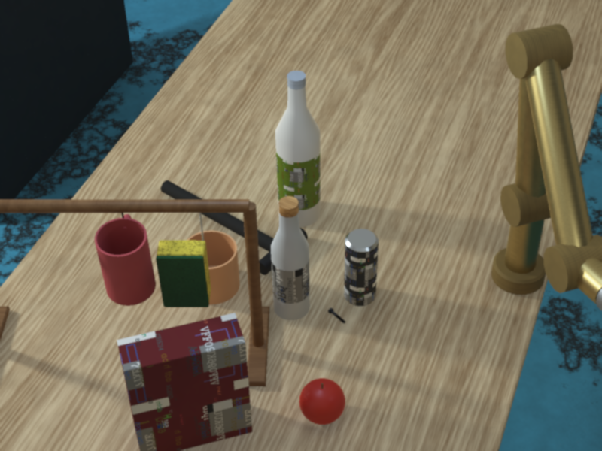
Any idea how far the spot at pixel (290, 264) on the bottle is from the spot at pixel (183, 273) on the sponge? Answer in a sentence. They're about 0.19 meters apart.
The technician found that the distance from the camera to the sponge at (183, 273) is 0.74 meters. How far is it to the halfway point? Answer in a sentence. It works out to 0.37 meters.
